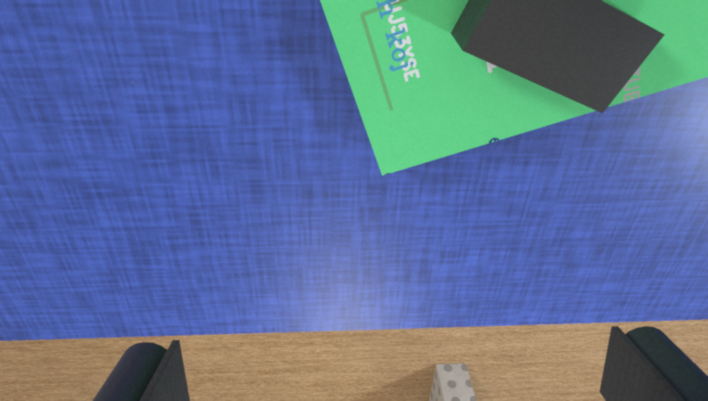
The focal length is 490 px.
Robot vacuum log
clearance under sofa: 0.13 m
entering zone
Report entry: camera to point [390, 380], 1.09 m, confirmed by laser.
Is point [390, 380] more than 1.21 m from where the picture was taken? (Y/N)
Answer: N
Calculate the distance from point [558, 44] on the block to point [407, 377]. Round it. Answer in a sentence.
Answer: I get 1.04 m.
